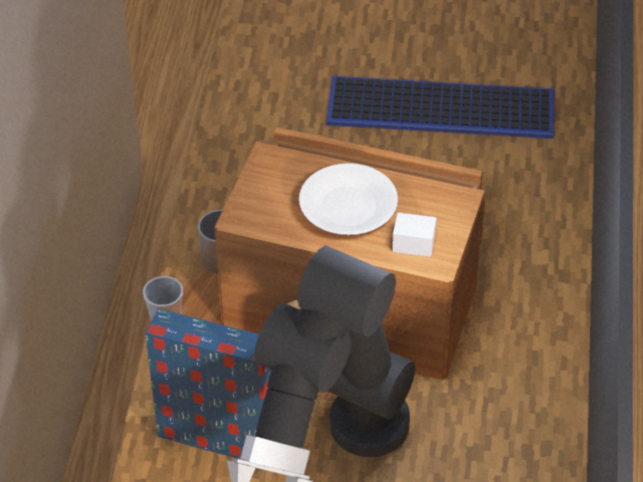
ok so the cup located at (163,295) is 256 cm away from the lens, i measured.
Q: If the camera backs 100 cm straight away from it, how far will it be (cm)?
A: That would be 356 cm.
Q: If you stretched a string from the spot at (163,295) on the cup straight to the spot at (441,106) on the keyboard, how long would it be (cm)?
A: Straight line: 59 cm.
